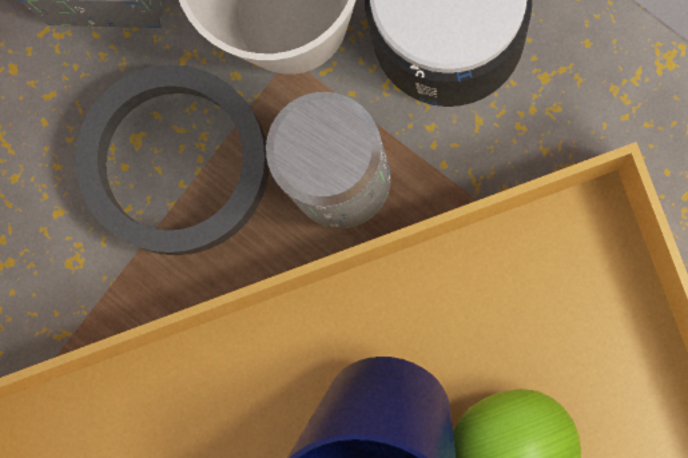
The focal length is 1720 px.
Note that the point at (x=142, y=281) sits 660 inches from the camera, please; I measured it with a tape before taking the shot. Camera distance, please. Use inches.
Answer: Roughly 36.4 inches. The 660 inches figure must have the wrong number or unit.
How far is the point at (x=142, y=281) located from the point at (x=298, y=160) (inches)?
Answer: 6.7 inches
